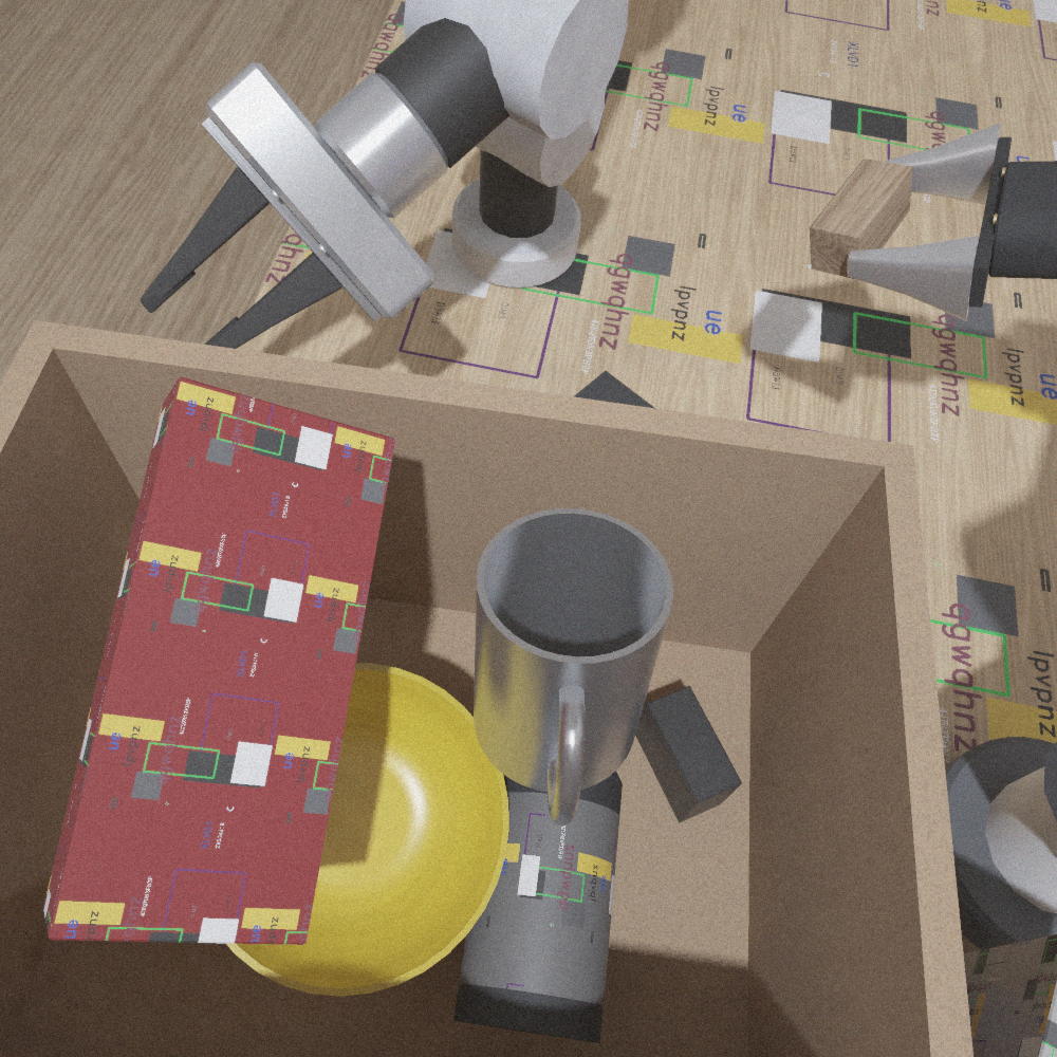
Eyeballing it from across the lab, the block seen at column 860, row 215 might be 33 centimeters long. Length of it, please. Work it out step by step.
Depth ≈ 46.8 cm
Edge pixels: (820, 269), (902, 165)
Size in the image = √((902 - 820)² + (269 - 165)²) = 132 px
Focal length ≈ 930 px
True size = depth · size in the image / focal length = 46.8 · 132 / 930 = 6.6 cm
